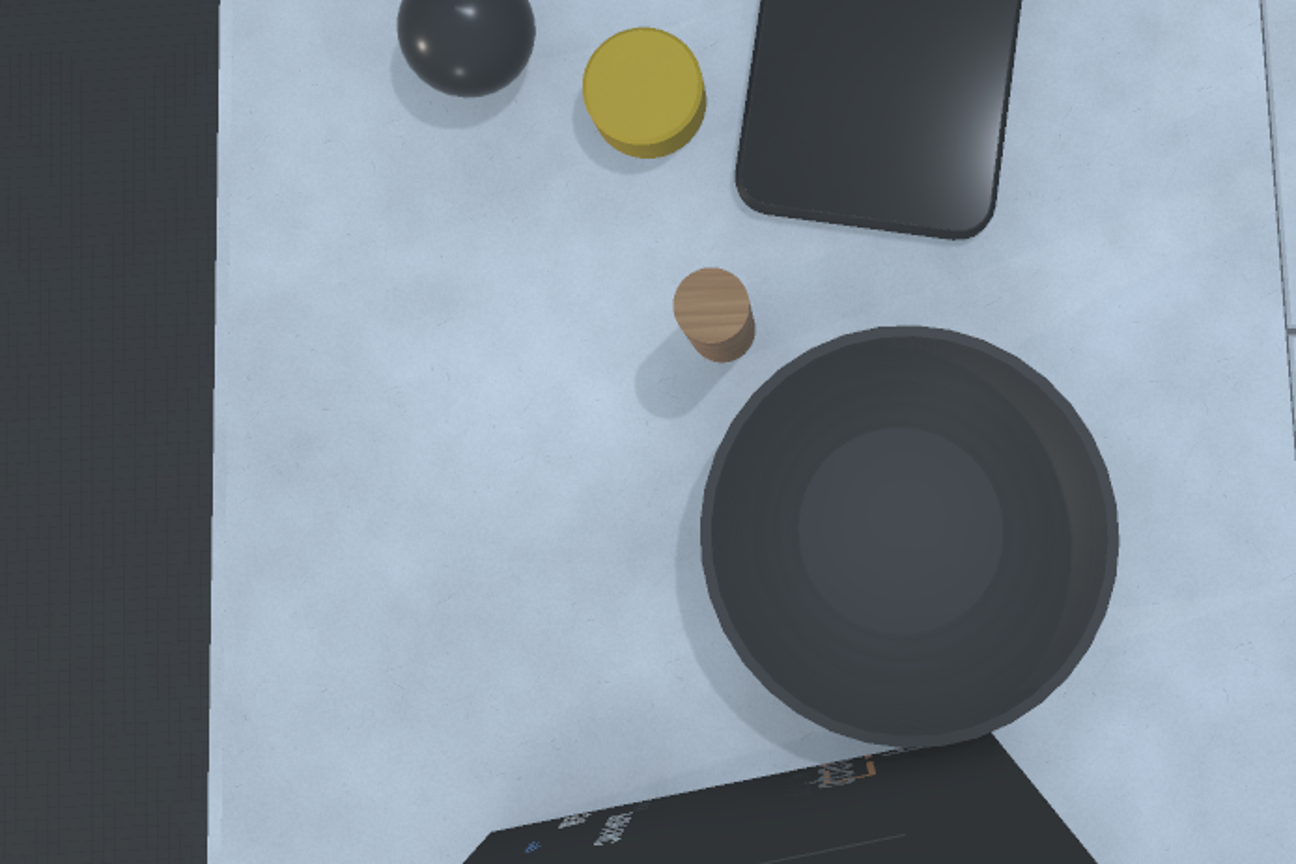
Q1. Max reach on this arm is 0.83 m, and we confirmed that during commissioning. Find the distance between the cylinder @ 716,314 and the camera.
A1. Approximately 0.381 m

